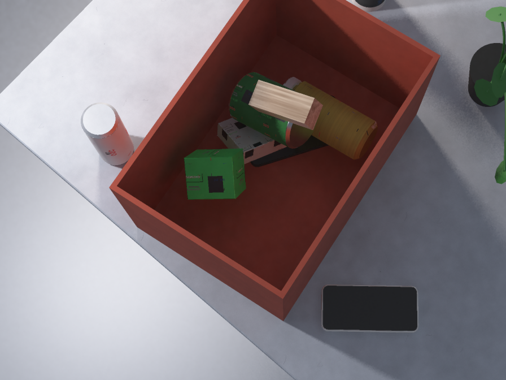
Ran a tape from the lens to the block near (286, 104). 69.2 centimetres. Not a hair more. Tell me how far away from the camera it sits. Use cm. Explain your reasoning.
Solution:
Depth ≈ 69.2 cm (from the question)
Answer: 69.2 cm
